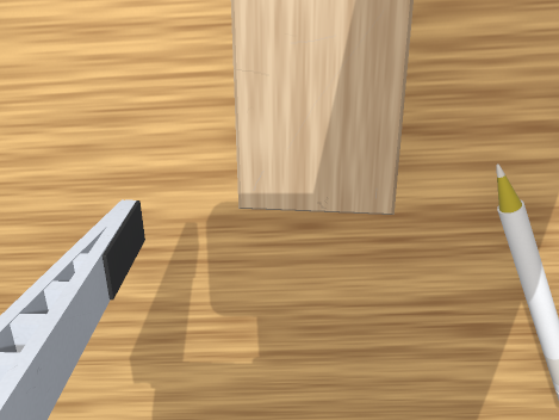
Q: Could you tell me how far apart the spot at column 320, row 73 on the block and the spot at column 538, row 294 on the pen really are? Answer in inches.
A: 5.3in
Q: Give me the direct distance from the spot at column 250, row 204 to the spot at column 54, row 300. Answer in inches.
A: 4.2in
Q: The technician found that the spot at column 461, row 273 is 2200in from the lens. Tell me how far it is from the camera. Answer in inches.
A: I think there's been a mix-up: it looks like 10.2in, not 2200in.
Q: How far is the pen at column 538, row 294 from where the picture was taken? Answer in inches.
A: 9.7in
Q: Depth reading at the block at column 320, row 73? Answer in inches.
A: 7.4in
